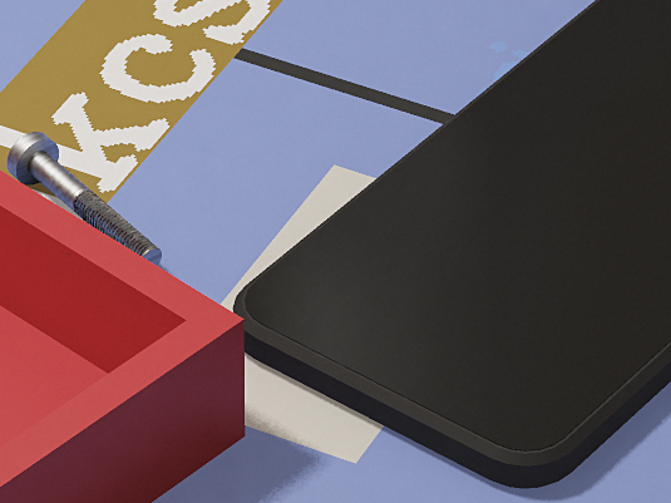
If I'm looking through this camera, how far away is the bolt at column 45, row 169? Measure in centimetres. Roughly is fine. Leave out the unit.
86

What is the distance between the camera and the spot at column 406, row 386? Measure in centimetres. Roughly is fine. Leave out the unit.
81

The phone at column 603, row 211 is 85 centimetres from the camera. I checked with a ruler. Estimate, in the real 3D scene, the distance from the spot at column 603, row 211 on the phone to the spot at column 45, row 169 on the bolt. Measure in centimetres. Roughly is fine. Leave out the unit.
10

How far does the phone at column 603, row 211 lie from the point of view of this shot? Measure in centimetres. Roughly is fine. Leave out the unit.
85

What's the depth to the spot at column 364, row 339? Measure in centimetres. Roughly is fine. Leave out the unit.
82

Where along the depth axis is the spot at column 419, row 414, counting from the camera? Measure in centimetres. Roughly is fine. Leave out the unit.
81

